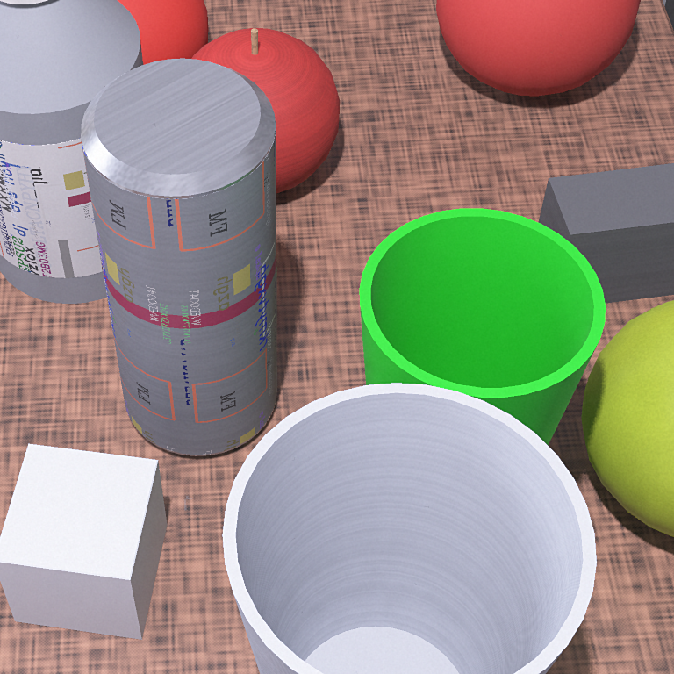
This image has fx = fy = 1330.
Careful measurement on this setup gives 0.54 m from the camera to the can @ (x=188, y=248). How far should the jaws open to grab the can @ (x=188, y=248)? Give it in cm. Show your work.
Depth ≈ 54.0 cm (from the question)
Edges: (101, 257), (275, 257)
Span in pixels = 275 - 101 = 174 px
True span = depth · span in pixels / focal length = 54.0 · 174 / 1330 = 7.1 cm
